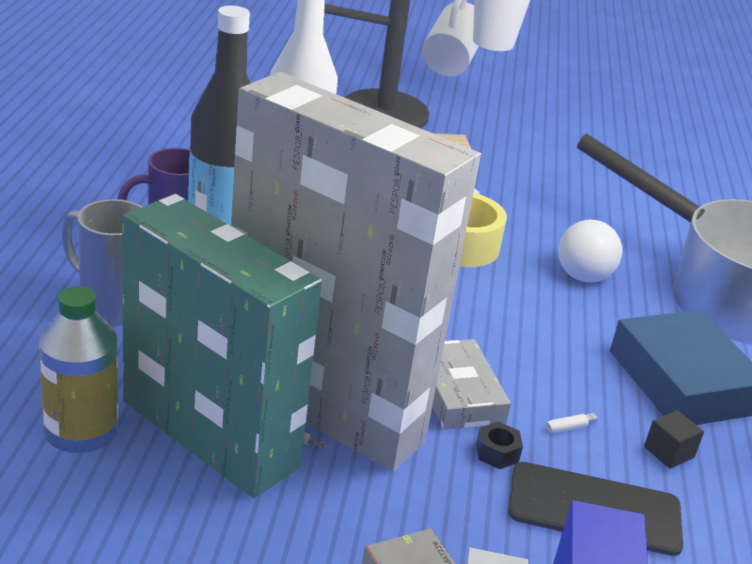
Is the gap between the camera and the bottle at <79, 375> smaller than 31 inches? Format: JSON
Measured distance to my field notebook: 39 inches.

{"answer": false}

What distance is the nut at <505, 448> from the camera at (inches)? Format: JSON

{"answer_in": 40}

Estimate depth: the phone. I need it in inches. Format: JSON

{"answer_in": 39}

